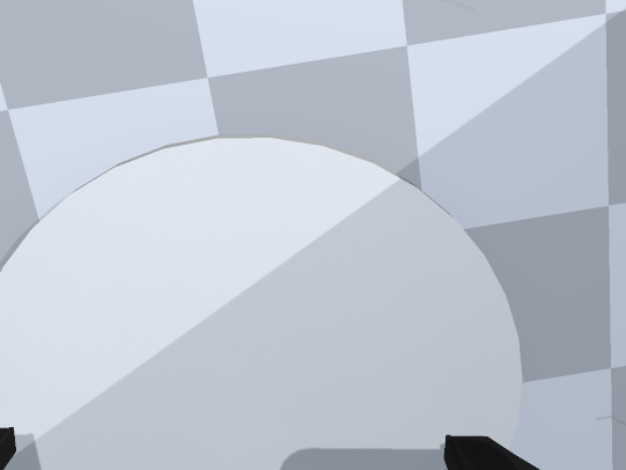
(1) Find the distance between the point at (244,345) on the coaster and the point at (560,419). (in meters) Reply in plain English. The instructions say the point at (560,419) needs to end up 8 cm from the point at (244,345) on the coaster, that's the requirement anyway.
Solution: It's about 0.065 m.
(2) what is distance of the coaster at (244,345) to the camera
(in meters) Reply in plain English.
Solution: It's roughly 0.111 m from the lens.
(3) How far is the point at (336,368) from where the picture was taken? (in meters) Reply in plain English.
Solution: Somewhere near 0.114 m.
